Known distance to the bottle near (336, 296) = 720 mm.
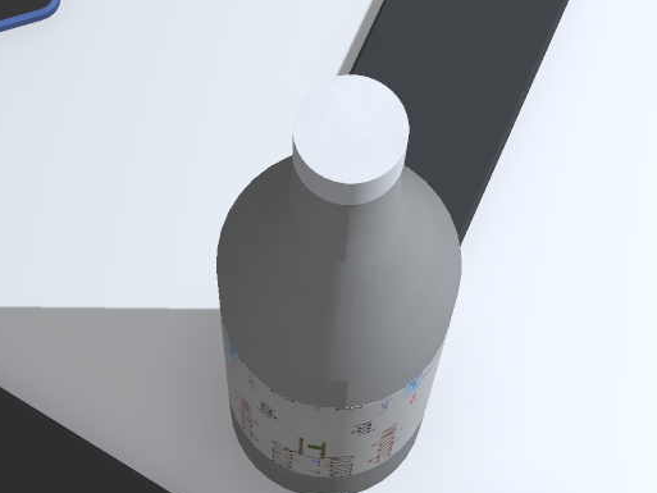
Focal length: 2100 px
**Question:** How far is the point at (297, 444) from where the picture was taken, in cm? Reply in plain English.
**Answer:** Relative to the camera, the point at (297, 444) sits at a depth of 86.8 cm.

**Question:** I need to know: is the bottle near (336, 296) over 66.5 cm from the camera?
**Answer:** yes

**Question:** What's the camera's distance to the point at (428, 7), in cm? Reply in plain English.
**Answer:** The point at (428, 7) has a depth from the camera of 103 cm.

